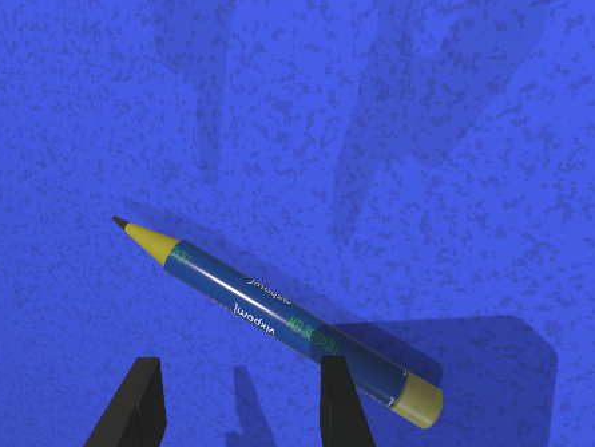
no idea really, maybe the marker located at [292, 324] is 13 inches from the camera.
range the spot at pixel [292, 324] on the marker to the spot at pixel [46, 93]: 6 inches
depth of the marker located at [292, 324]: 6 inches
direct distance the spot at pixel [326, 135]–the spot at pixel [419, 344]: 3 inches
